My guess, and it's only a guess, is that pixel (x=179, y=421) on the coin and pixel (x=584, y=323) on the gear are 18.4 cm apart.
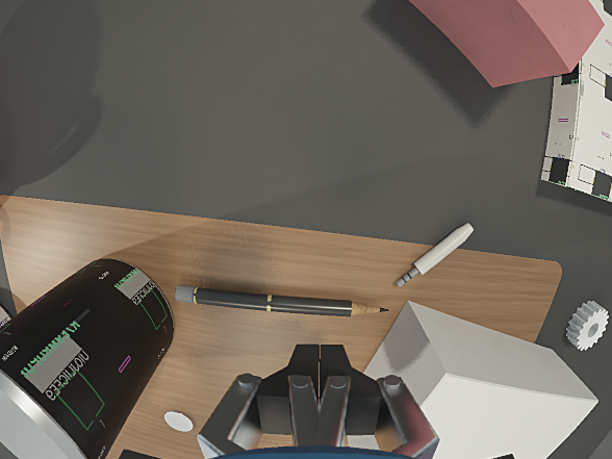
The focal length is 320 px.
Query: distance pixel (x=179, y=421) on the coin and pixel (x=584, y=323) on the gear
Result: 30.9 cm
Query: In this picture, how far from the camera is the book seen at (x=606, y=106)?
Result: 11.2 cm
